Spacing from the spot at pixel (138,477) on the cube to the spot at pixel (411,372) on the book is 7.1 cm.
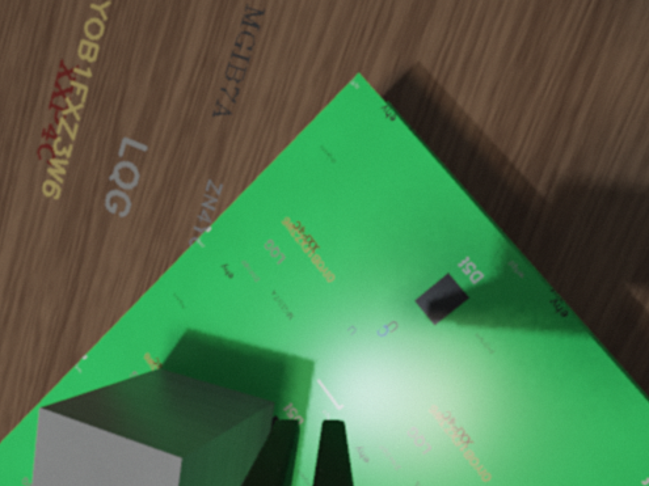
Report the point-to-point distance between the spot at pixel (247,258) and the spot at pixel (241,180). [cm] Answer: Approx. 4.6 cm.
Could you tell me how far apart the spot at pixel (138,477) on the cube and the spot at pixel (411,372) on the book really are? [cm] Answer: 7.1 cm.
